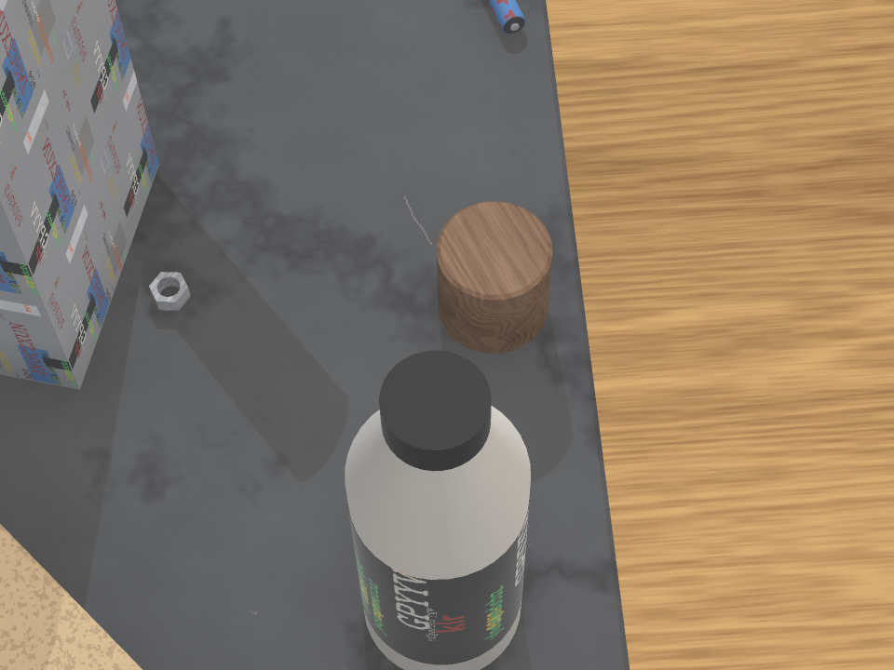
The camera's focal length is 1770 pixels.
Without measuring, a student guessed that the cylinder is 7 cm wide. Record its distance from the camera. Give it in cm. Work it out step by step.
Actual span ≈ 3.9 cm
Endpoints: (438, 277), (549, 277)
Span in pixels = 549 - 438 = 111 px
Depth = focal length · actual span / span in pixels = 1770 · 3.9 / 111 = 62.2 cm
